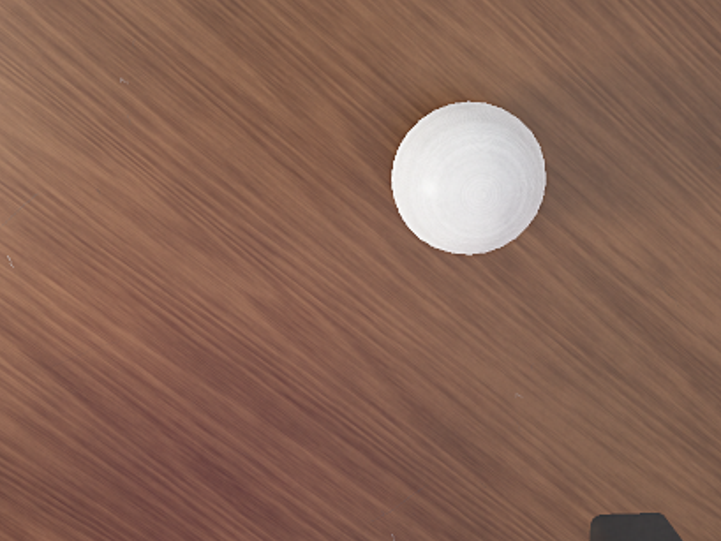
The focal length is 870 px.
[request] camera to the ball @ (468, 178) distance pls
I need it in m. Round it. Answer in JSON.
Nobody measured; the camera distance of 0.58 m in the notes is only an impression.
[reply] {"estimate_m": 0.31}
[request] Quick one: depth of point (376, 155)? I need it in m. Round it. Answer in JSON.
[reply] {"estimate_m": 0.36}
